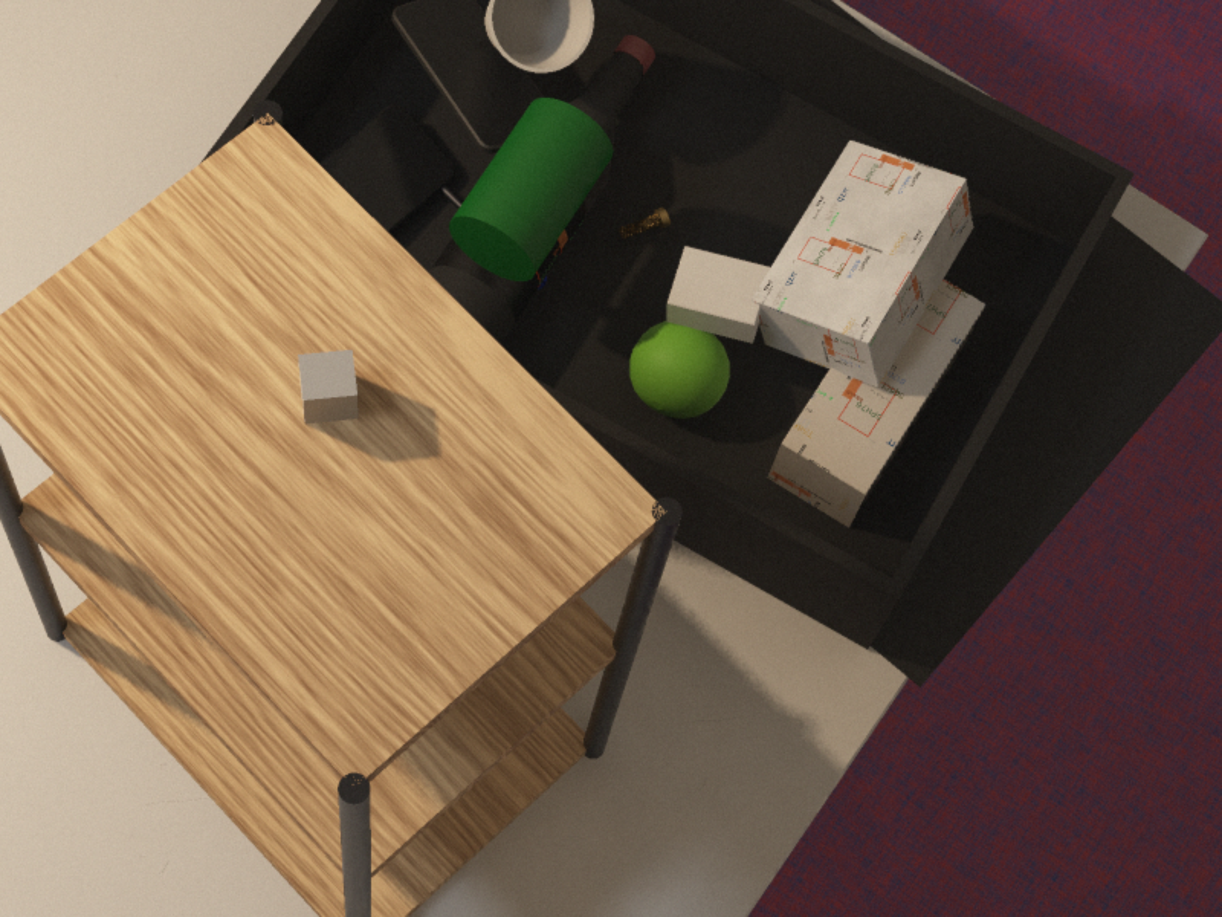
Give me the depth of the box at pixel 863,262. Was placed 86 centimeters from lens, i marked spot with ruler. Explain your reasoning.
Depth ~ 86.0 cm (as stated)
No estimate is needed, so the answer is 86.0 cm.
